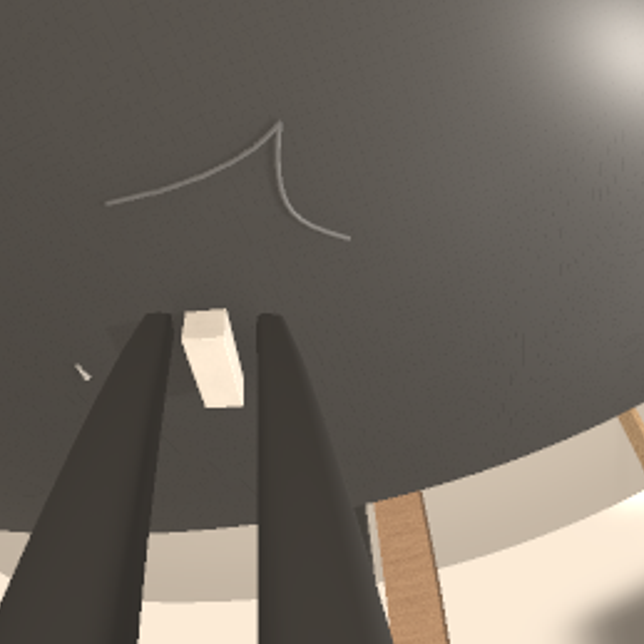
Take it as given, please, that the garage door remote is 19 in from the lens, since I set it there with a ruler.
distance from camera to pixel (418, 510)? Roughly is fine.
about 76 in
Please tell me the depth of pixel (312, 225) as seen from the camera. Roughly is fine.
about 18 in
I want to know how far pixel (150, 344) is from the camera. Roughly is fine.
about 5 in
